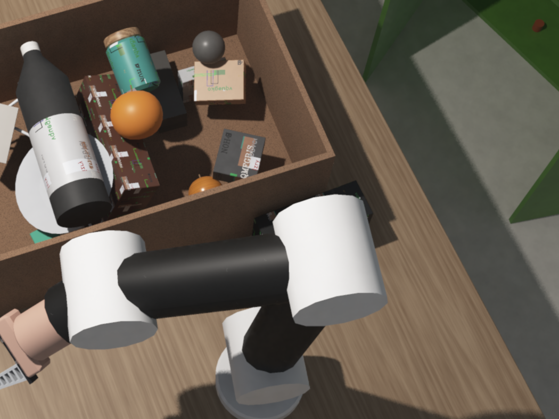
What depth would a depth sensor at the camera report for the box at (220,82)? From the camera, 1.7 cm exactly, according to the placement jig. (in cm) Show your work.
1.7 cm can't be right, so I'll go by the picture.
Physical span ≈ 8.9 cm
Edge pixels: (194, 83), (245, 81)
Span in the image = sqrt((245 - 194)^2 + (83 - 81)^2) = 51 px
Focal length ≈ 1010 px
Distance from the camera = focal length * physical span / span in the image = 1010 * 8.9 / 51 = 176.3 cm
